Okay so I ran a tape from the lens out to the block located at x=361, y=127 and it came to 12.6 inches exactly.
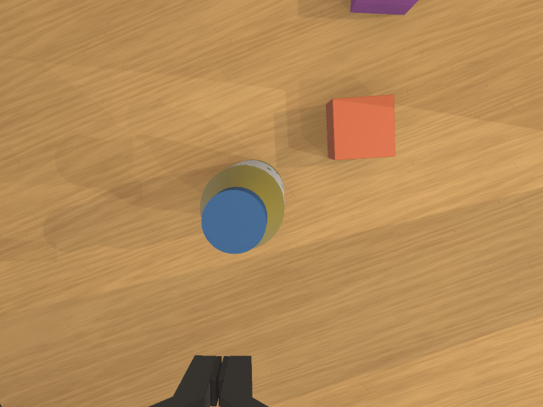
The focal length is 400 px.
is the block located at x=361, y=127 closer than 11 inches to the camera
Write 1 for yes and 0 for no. 0
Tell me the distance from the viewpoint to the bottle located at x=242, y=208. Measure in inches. 8.8
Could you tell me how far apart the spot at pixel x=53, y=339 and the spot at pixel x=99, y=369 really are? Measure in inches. 2.2
